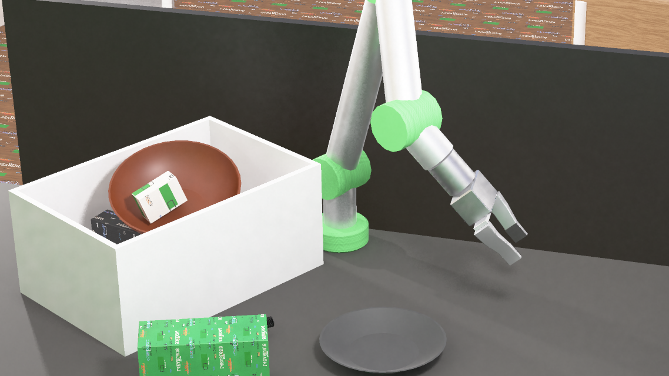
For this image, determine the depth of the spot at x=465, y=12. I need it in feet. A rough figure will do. That's 20 ft.
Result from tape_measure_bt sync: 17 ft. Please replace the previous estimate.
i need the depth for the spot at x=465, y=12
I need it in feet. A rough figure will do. 17 ft.
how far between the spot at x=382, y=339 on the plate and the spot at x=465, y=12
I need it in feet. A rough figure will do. It comes to 11 ft.
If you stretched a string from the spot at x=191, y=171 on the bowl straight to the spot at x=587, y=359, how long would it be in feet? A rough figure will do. Straight line: 2 ft.
